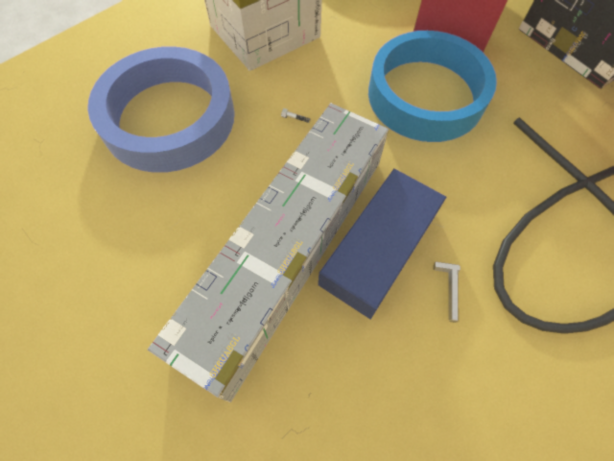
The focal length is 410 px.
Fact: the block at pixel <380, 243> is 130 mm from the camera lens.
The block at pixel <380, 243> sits 130 mm from the camera.
